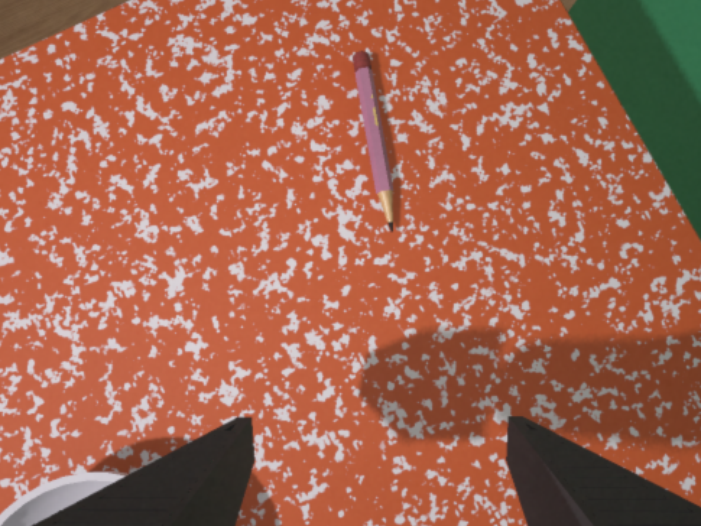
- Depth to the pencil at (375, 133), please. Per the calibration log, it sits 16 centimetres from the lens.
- 16 centimetres
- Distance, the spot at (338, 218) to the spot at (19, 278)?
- 11.2 centimetres
